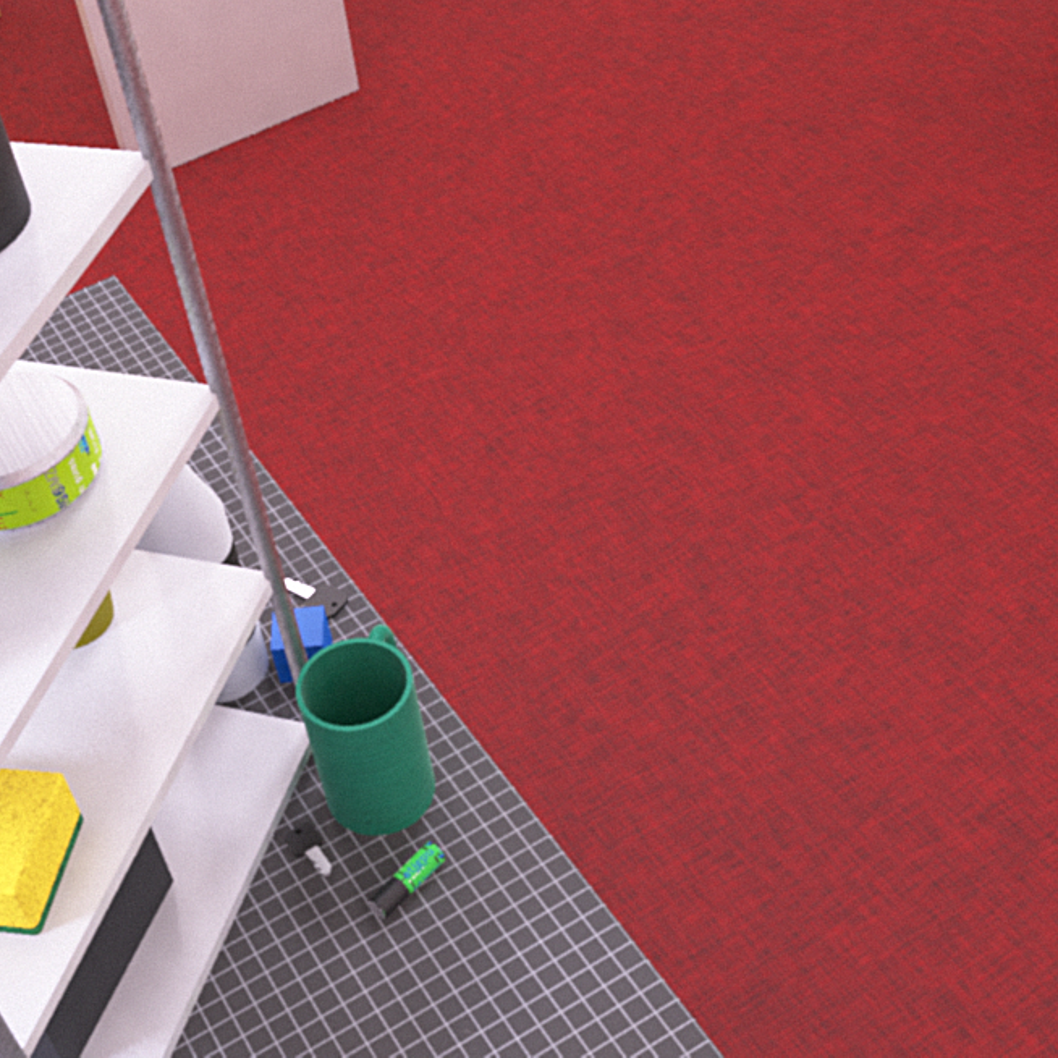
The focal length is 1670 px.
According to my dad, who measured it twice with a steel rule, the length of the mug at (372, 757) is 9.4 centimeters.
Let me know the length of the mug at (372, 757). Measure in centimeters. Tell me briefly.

9.4 centimetres end to end.

